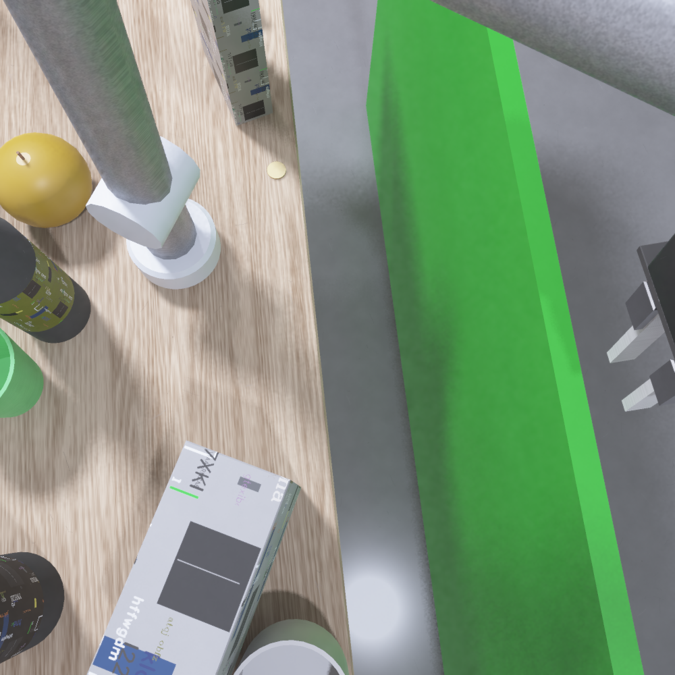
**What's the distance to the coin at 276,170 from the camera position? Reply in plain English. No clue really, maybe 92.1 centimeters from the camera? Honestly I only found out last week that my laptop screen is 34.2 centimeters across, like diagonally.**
It's 61.7 centimeters away.

